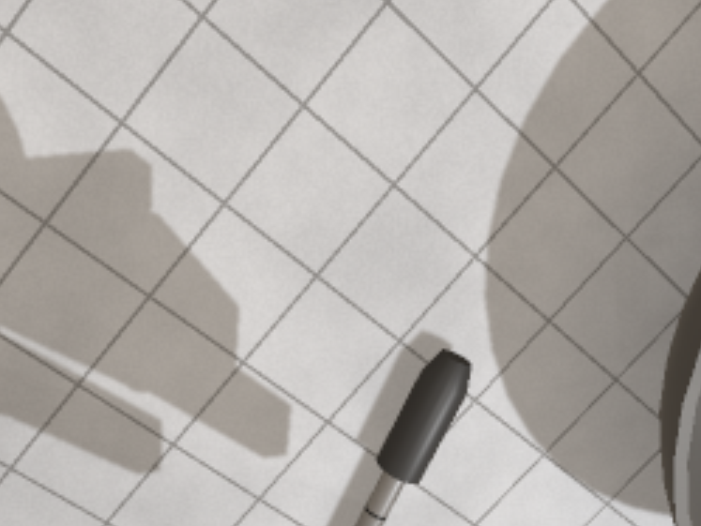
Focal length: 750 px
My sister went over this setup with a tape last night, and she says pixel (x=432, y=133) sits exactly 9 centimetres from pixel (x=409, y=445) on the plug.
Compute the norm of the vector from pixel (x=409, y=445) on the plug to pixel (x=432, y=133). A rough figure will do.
9 centimetres.
